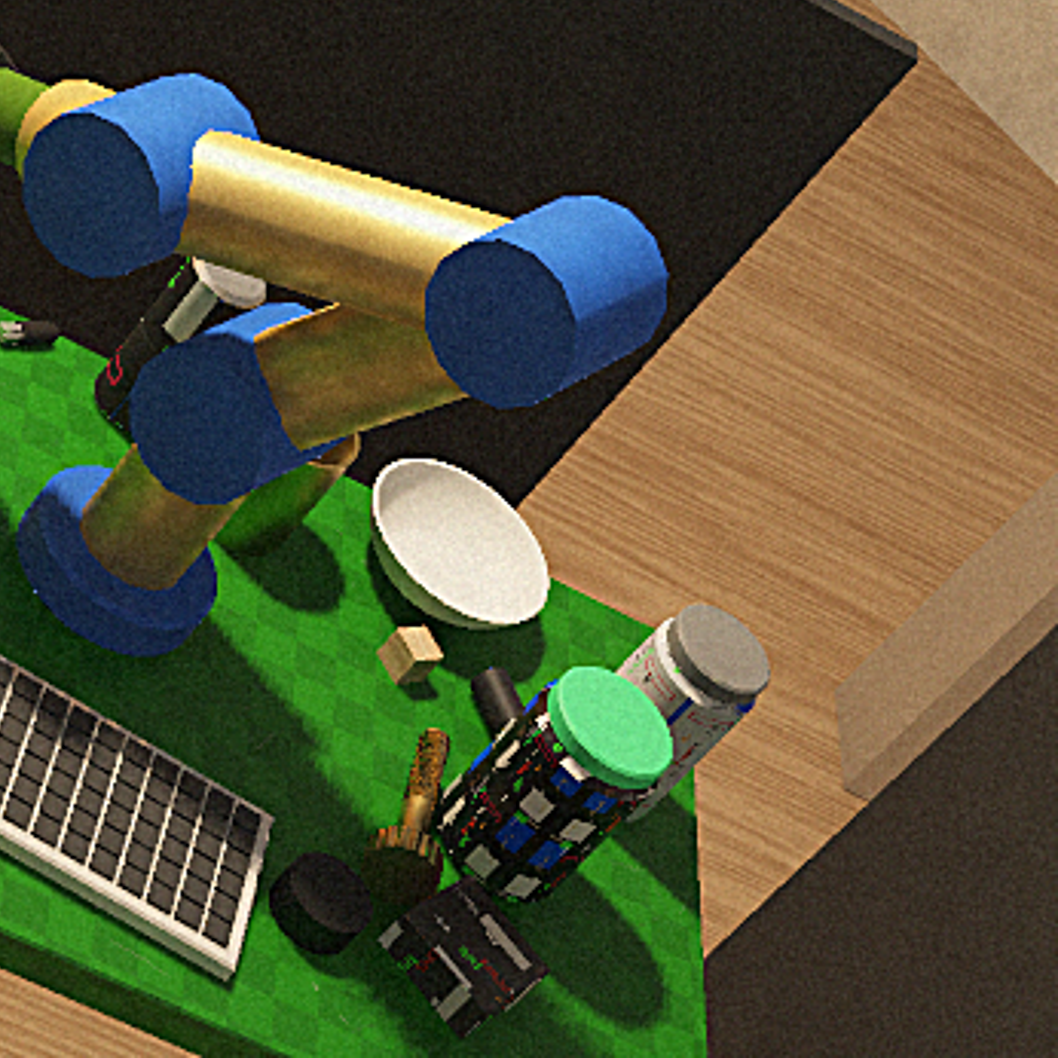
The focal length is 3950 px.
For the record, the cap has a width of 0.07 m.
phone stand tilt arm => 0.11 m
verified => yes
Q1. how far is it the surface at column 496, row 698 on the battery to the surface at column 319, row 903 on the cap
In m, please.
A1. Around 0.35 m

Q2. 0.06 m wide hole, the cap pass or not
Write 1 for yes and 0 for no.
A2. 0

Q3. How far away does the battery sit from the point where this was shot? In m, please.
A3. Around 3.23 m

